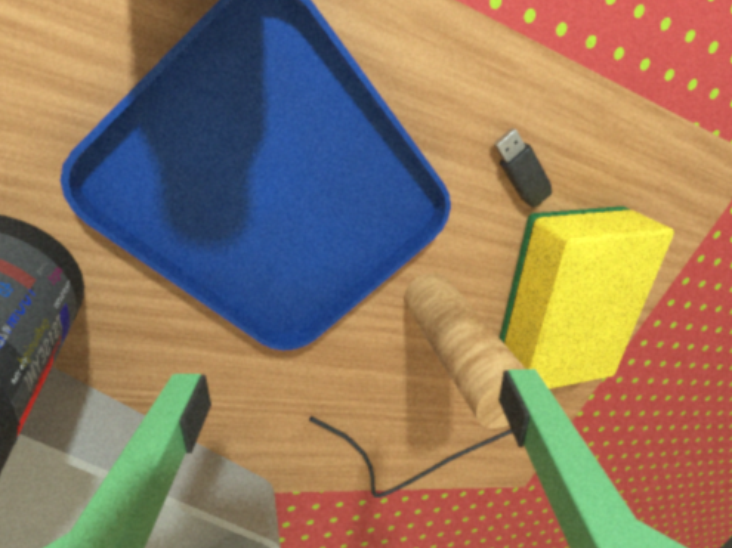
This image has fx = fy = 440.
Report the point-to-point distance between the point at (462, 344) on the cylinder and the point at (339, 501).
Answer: ~208 mm
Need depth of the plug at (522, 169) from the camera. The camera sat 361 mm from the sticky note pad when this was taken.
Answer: ~226 mm
